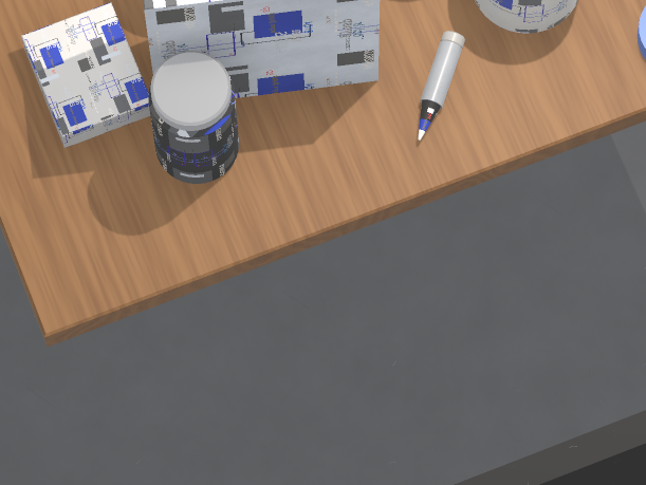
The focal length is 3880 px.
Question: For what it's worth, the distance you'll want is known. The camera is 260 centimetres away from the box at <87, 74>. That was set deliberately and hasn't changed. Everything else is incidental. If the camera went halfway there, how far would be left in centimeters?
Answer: 130cm

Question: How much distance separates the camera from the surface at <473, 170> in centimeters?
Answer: 260cm

